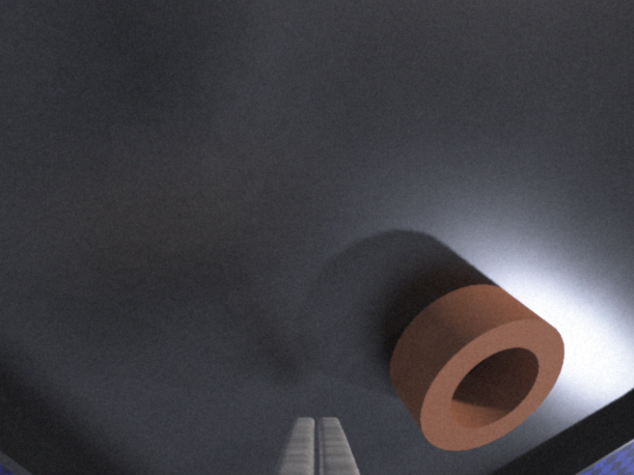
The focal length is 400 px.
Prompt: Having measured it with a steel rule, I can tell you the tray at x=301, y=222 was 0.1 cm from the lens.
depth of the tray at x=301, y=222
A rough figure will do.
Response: It looks closer to 0.1 m, so I'd double-check that 0.1 cm.

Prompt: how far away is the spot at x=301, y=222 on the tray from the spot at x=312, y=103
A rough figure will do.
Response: Around 0.03 m.

